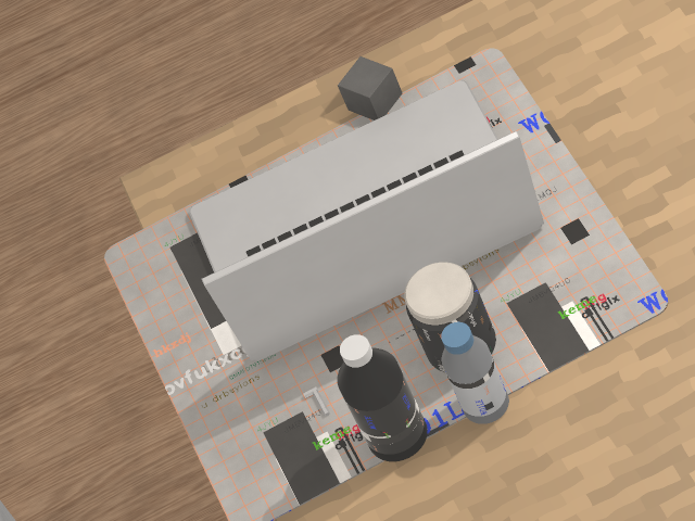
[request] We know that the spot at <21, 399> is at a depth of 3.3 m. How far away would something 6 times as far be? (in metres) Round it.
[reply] 19.8 m
